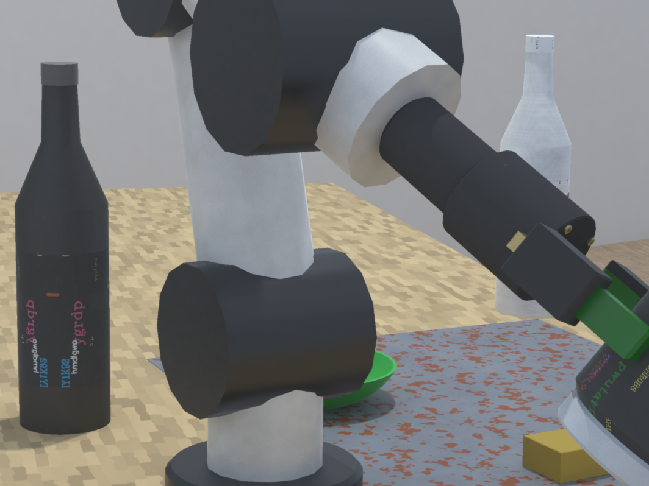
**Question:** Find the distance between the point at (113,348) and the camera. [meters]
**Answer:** Approximately 1.611 m.

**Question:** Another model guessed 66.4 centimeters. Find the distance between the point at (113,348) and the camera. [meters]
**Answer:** Approximately 1.611 m.

